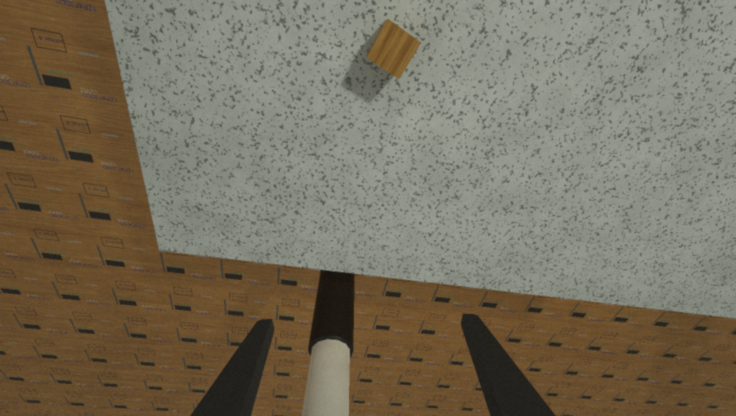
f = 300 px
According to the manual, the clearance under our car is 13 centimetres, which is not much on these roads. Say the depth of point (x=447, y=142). 39.3 centimetres
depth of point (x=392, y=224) 45.7 centimetres
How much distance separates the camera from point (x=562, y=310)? 195.4 centimetres
